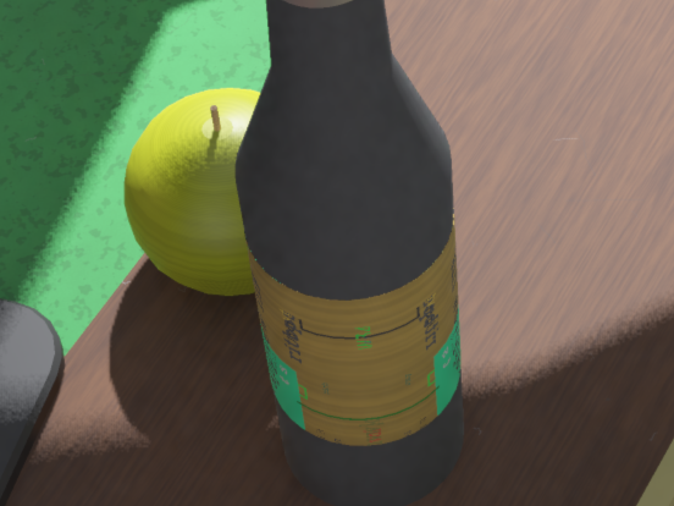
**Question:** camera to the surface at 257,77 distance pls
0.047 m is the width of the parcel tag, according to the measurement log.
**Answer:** 0.772 m.

